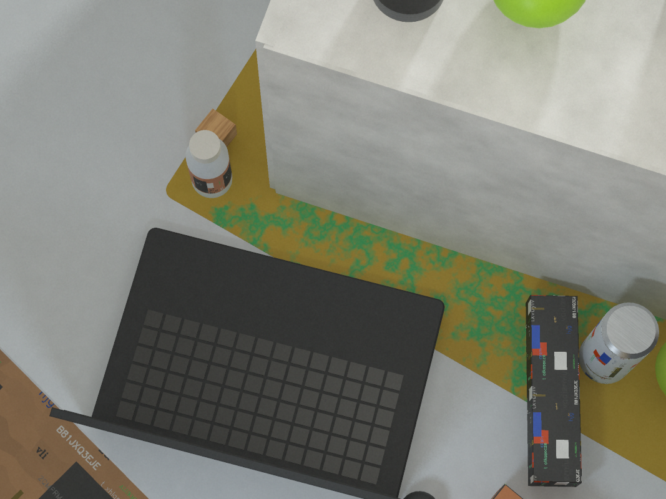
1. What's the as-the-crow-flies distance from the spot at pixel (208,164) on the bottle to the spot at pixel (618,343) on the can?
42.7 cm
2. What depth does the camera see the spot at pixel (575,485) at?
146.3 cm
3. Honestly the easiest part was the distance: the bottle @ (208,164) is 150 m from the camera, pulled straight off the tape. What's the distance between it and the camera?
I think there's been a mix-up: it looks like 146.8 cm, not 150 m.
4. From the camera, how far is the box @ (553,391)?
146.4 cm
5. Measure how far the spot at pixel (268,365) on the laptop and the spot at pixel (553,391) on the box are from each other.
28 cm
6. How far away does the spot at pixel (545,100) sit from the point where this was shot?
117.9 cm
